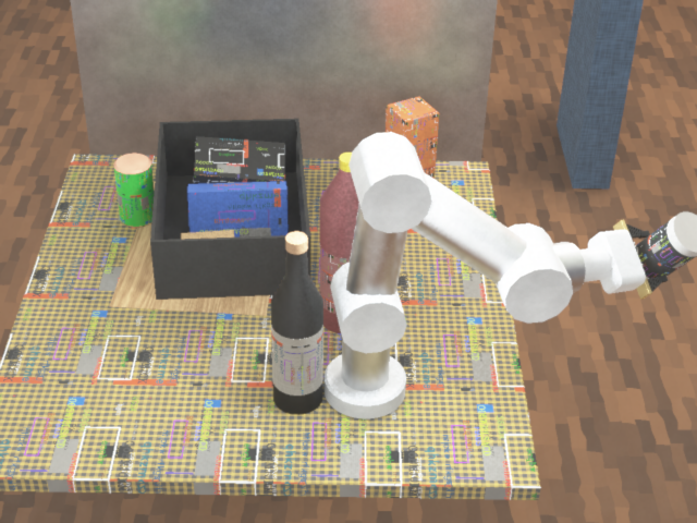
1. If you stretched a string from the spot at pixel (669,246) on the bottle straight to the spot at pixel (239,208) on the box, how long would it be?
77 centimeters
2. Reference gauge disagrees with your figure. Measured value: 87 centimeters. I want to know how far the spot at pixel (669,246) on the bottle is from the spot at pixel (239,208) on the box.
87 centimeters
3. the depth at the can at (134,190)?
241 centimeters
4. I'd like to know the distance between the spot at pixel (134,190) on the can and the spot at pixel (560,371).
144 centimeters
